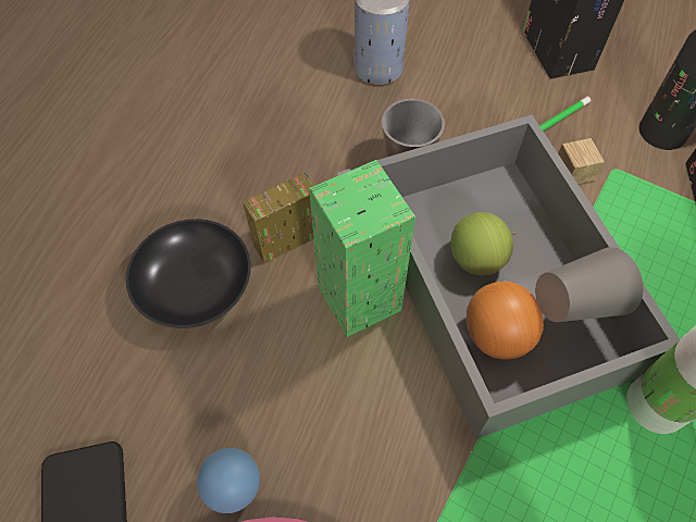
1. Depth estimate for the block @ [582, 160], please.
77.6 cm
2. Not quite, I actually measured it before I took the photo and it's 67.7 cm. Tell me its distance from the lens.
67.7 cm
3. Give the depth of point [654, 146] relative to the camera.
72.6 cm
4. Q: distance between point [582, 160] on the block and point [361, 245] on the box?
31.2 cm
